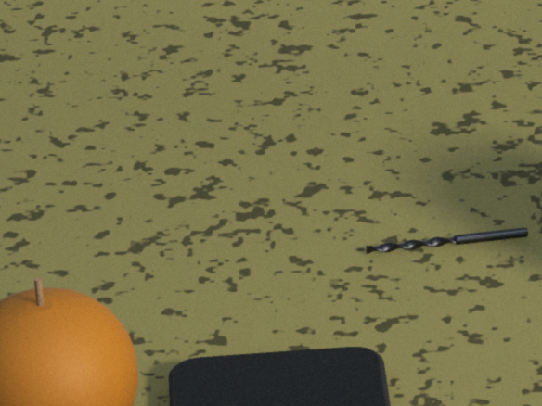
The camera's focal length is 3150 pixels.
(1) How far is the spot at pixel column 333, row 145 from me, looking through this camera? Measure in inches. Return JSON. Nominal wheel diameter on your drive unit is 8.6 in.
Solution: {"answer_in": 51}
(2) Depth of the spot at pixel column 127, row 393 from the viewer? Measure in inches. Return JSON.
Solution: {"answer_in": 43}
